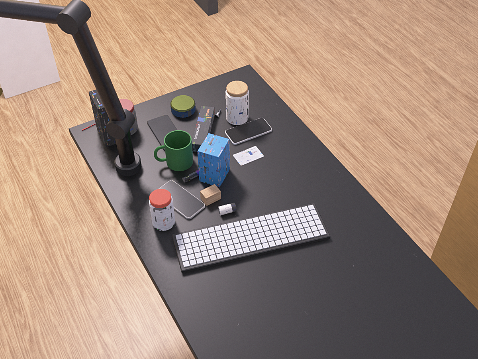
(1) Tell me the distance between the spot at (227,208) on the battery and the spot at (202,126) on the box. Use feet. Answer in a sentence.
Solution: They're about 1.1 feet apart.
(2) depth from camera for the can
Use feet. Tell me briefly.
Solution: About 7 feet from the camera.
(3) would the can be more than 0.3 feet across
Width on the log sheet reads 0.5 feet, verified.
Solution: yes
